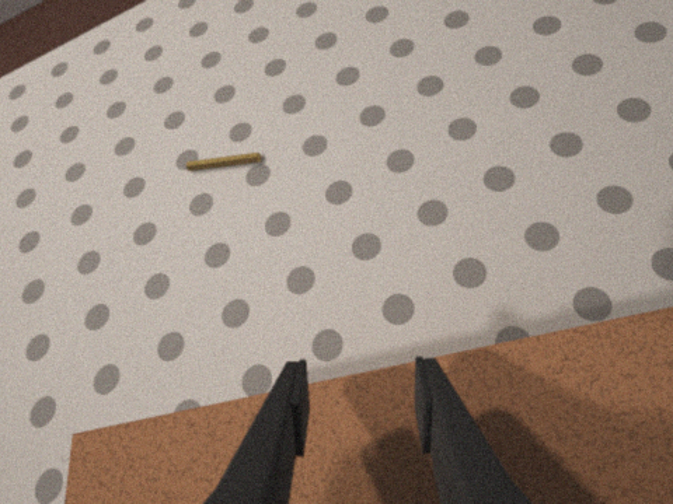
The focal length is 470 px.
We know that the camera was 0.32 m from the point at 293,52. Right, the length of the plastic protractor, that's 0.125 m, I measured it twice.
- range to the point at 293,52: 0.32 m
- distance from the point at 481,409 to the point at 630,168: 0.167 m
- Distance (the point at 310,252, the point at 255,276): 0.032 m
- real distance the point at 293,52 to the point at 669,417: 0.295 m
